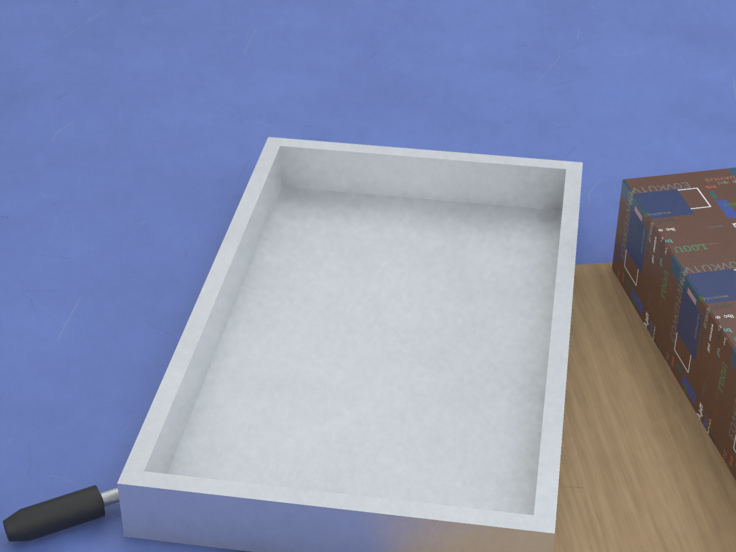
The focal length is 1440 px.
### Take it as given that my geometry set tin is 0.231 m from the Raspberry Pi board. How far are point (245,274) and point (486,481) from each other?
About 0.172 m.

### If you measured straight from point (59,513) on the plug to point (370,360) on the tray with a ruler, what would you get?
About 0.153 m.

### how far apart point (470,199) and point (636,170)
About 0.098 m.

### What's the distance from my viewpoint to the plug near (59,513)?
About 0.536 m.

